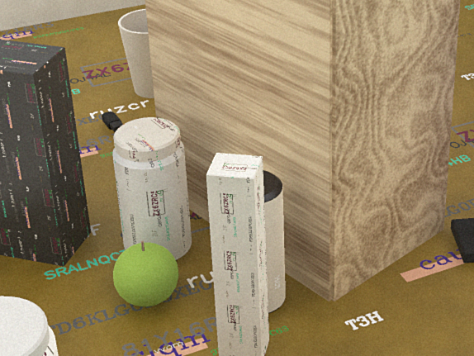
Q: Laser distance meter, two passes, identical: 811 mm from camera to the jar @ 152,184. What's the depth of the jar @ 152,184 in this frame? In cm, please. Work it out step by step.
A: Distance = 81.1 cm, as given
Answer: 81.1 cm
